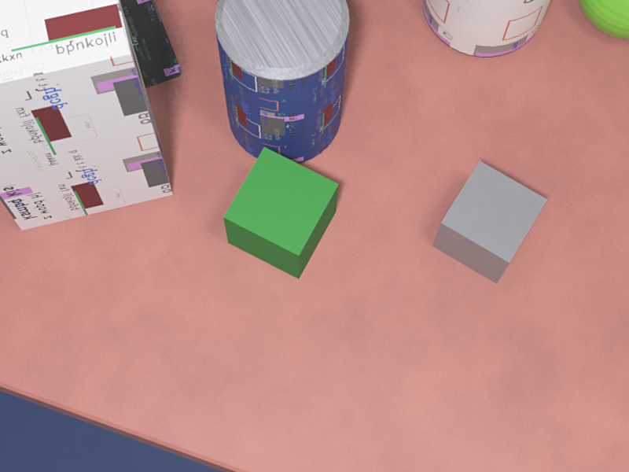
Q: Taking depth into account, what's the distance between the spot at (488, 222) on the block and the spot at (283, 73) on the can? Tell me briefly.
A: Estimated: 0.143 m.
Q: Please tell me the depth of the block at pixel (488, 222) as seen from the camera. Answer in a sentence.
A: The block at pixel (488, 222) sits about 0.629 m away.
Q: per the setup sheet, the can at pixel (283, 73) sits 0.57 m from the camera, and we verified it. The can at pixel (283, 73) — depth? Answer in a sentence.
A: The camera is 0.57 m from the can at pixel (283, 73).
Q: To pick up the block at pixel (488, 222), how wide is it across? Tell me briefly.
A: 0.042 m wide.
